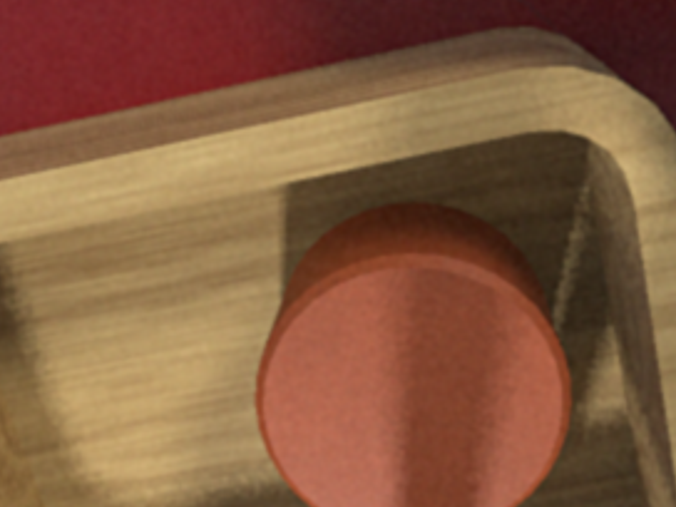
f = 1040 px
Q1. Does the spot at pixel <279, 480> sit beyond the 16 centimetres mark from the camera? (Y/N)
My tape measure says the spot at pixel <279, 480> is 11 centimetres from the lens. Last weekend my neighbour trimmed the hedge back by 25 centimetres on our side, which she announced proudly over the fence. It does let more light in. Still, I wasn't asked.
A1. N.

